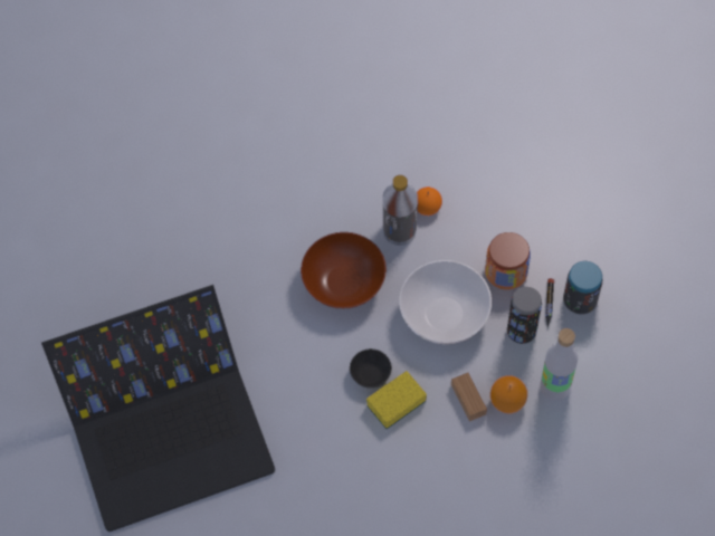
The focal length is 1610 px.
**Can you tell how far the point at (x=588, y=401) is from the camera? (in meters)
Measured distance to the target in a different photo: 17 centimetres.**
3.11 m, roughly.

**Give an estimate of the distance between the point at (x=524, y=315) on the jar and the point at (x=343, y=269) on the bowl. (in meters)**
Close to 0.4 m.

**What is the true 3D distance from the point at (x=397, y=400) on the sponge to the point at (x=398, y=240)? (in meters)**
roughly 0.36 m

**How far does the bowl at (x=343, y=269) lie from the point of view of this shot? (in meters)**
Roughly 3.24 m.

